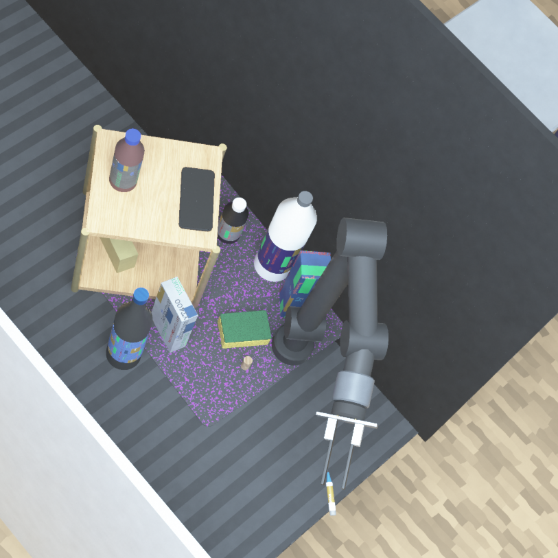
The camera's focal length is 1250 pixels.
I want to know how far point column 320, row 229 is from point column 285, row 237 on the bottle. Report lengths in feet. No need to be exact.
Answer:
The straight-line distance between point column 285, row 237 on the bottle and point column 320, row 229 is 2 feet.
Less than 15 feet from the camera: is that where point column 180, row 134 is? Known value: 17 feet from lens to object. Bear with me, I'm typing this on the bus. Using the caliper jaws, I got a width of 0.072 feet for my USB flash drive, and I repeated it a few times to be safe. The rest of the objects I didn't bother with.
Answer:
no
